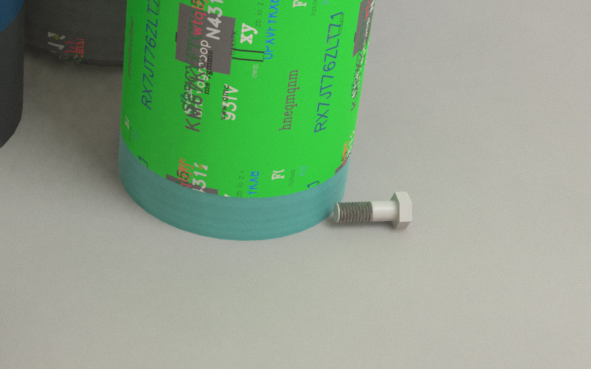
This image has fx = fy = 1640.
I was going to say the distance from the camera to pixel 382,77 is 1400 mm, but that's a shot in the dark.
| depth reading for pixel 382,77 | 541 mm. |
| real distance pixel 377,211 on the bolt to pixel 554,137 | 83 mm. |
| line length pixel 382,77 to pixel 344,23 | 111 mm. |
